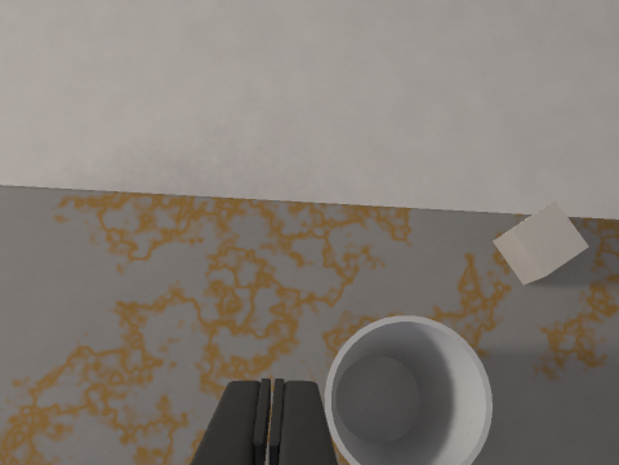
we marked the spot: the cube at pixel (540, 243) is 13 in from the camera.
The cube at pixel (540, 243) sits 13 in from the camera.
